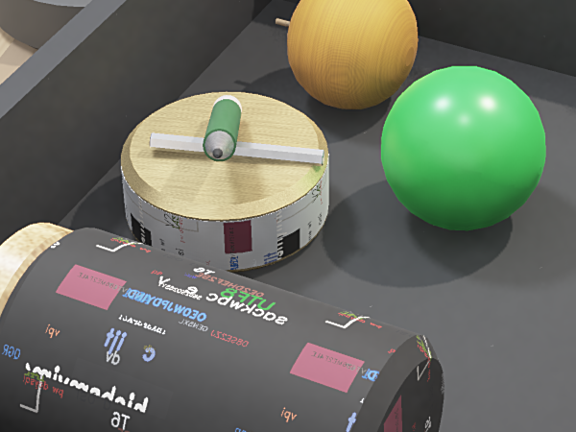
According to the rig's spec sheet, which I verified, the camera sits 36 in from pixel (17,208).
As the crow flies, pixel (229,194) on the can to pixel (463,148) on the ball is 4.6 in.
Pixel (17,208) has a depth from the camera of 36 in.
